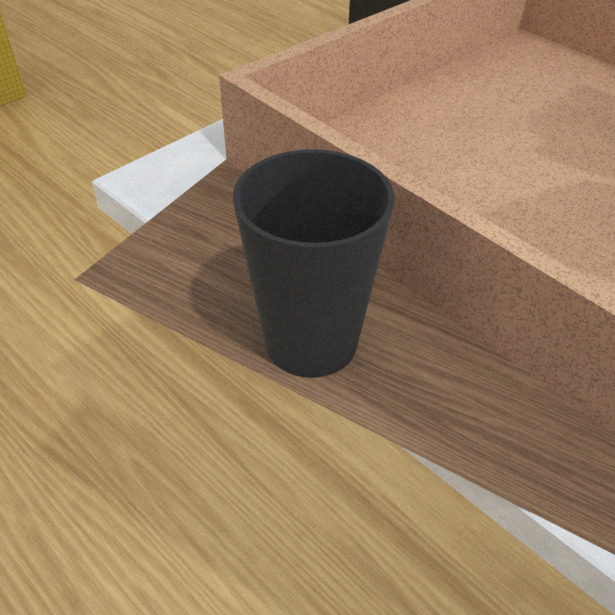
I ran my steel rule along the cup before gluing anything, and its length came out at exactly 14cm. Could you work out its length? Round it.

14cm

